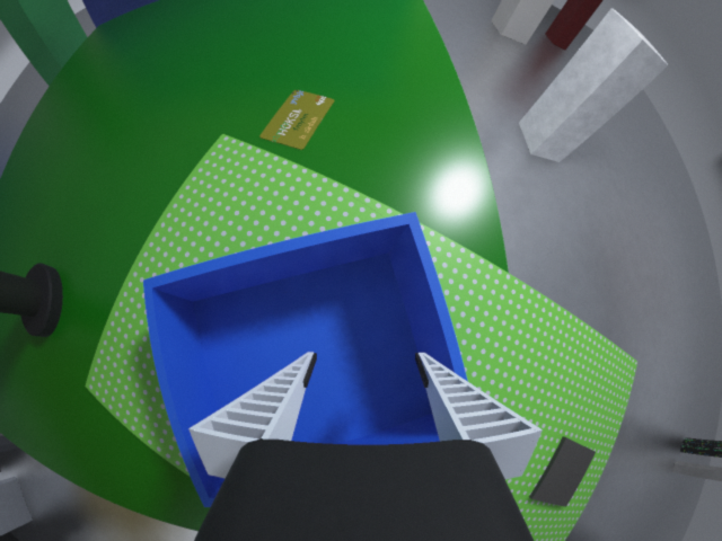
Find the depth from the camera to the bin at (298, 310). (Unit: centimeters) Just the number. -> 22.9
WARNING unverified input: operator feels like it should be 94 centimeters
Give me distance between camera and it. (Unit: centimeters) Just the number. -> 22.9
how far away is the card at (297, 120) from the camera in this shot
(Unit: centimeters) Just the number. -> 28
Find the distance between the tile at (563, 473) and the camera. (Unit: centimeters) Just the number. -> 21.1
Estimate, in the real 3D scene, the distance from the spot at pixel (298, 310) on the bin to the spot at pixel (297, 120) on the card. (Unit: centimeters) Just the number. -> 20.8
